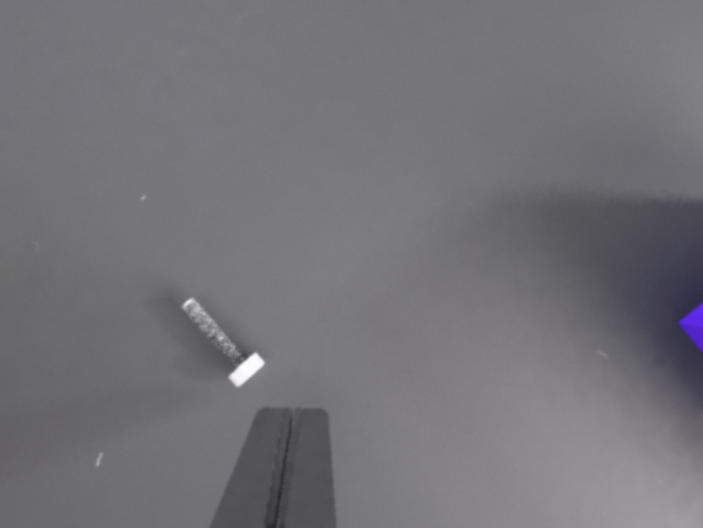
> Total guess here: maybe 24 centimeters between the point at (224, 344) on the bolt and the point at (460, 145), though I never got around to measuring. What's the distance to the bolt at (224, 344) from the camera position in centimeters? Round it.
14
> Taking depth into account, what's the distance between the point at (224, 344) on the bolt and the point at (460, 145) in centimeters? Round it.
8
